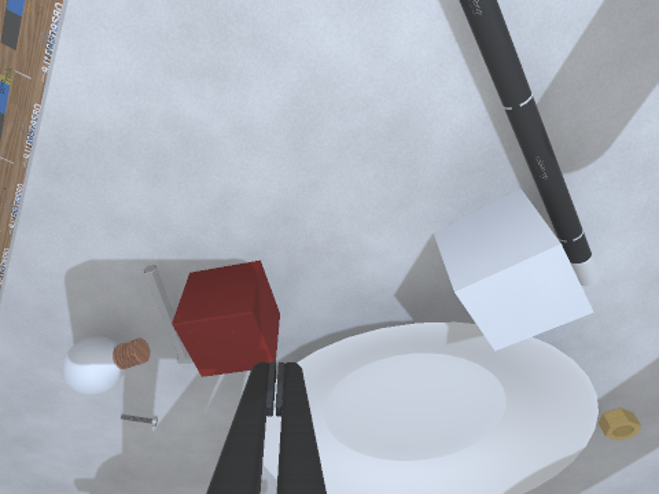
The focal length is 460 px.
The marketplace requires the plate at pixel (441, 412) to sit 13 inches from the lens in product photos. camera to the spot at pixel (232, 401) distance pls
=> 10 inches
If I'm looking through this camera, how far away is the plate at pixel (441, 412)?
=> 10.1 inches
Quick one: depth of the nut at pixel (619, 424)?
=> 10.1 inches
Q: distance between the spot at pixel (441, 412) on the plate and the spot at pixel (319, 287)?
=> 4.3 inches
